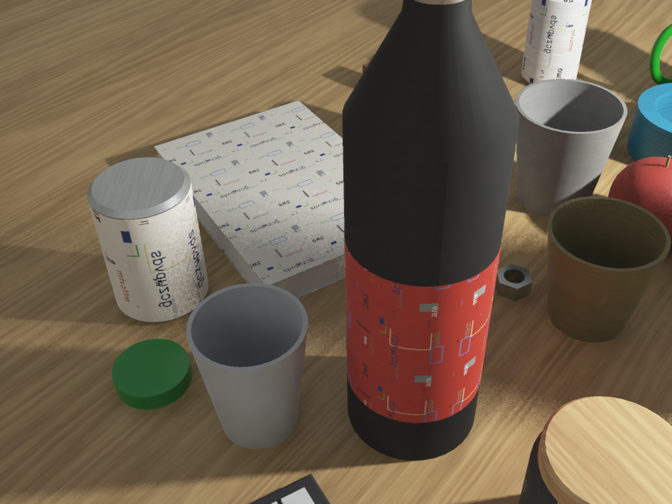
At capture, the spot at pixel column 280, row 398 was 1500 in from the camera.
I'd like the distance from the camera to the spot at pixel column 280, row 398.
I think there's been a mix-up: it looks like 19 in, not 1500 in.
